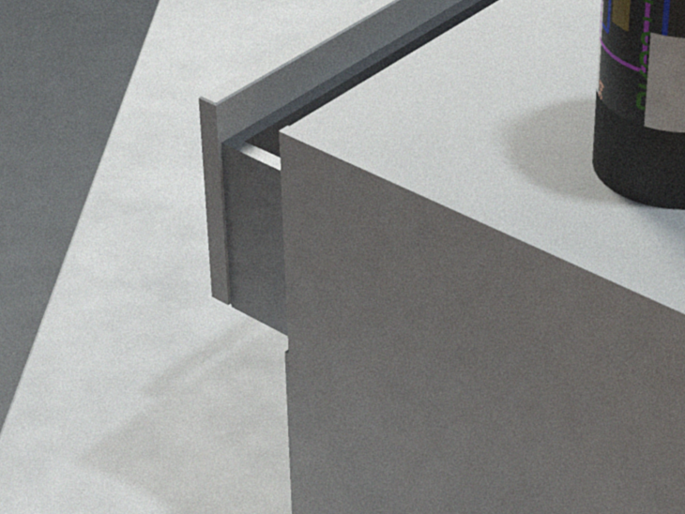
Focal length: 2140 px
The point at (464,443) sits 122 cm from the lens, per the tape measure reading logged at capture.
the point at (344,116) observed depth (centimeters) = 122
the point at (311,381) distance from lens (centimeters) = 129
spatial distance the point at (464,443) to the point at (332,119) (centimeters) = 20
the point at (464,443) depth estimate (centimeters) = 122
